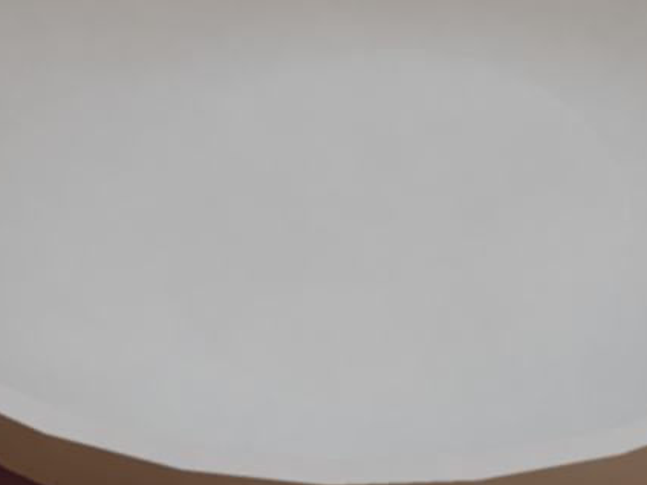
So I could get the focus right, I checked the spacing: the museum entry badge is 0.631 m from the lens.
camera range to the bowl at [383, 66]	0.332 m
